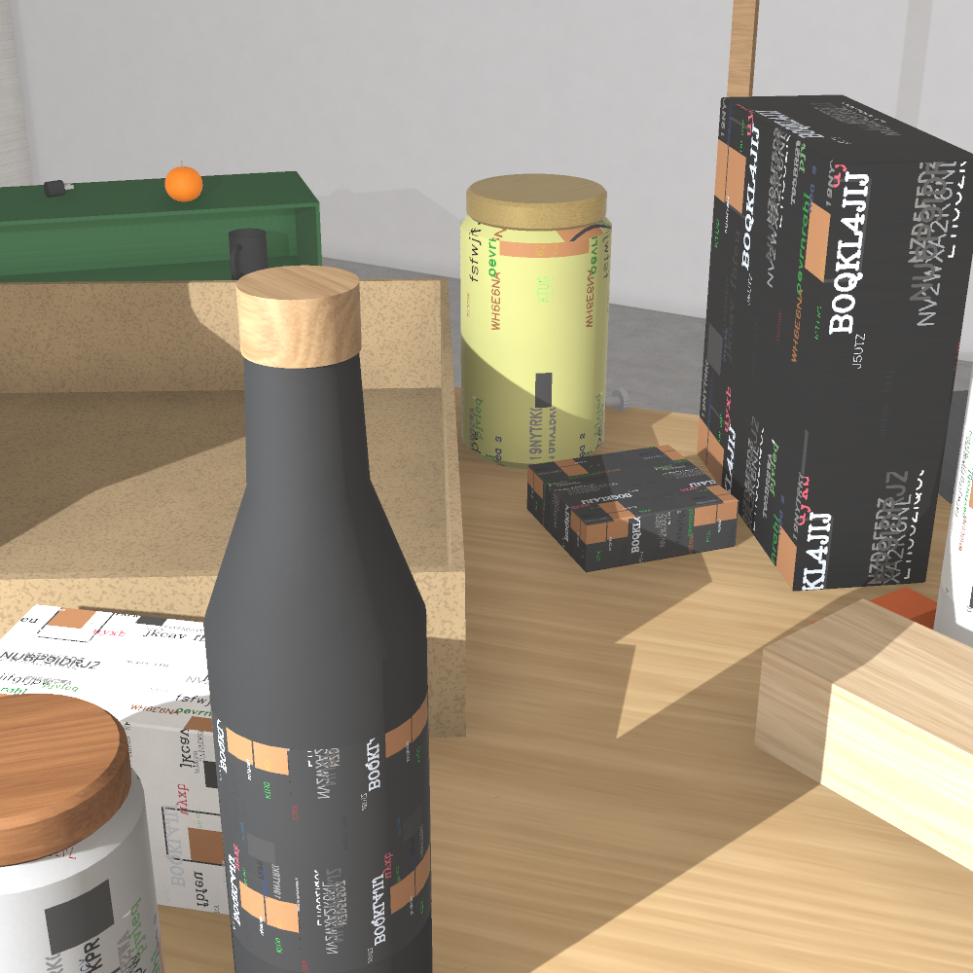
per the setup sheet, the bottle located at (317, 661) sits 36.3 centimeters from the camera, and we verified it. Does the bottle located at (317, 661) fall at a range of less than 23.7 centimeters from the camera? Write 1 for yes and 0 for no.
0
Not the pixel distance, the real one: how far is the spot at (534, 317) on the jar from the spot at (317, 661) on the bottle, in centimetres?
44.5
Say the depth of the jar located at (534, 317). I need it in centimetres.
78.1
